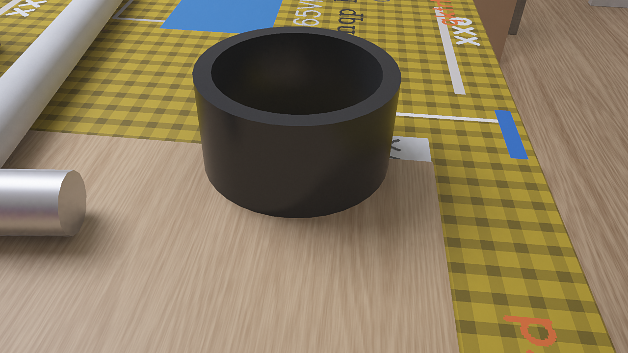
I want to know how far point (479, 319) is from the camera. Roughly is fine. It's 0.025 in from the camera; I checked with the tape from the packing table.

Roughly 7 in. The 0.025 in figure must have the wrong number or unit.

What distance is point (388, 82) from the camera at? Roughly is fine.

Roughly 9 in

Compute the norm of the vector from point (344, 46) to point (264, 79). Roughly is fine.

Roughly 2 in

